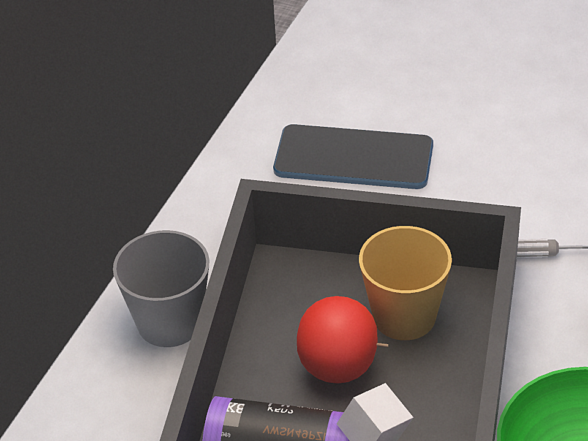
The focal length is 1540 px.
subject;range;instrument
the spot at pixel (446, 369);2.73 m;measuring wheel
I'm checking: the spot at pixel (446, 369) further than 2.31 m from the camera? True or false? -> True
